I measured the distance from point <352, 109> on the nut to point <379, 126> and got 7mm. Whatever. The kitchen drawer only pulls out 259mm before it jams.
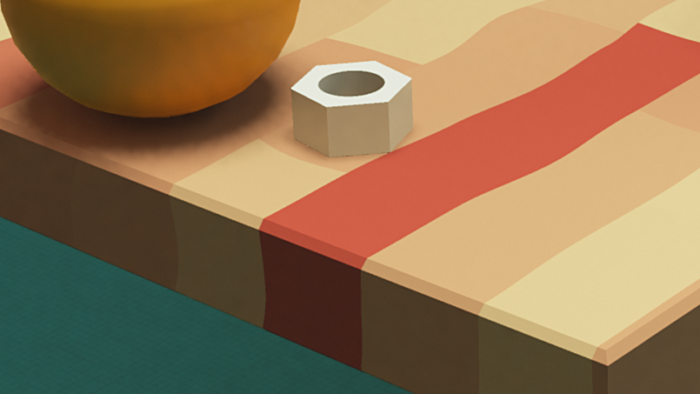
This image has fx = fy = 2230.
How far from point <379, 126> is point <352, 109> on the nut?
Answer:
It's 7mm.
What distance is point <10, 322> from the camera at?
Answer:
1803mm from the camera.
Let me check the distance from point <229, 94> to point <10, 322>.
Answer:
Straight line: 1358mm.
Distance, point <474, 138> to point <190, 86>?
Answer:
It comes to 60mm.
